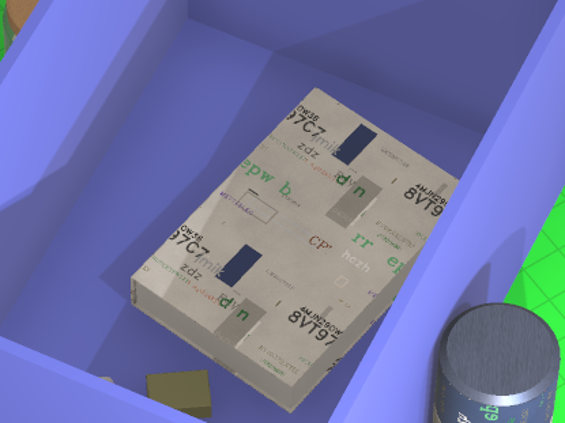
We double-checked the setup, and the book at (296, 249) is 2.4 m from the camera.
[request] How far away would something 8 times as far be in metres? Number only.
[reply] 19.2
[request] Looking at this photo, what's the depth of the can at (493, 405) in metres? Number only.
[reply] 2.24
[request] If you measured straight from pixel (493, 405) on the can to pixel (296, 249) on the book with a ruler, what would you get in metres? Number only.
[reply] 0.21
